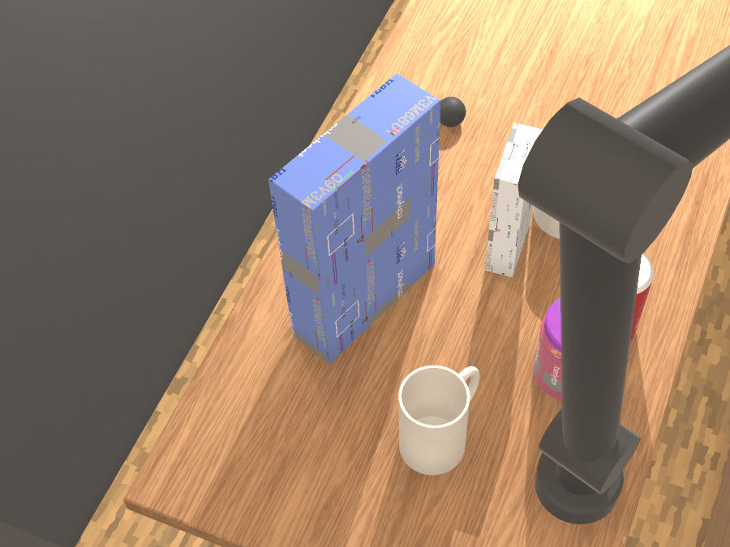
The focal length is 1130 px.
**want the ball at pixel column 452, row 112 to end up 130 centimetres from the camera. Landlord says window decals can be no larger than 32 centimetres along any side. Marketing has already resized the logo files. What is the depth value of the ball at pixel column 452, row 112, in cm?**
147.8

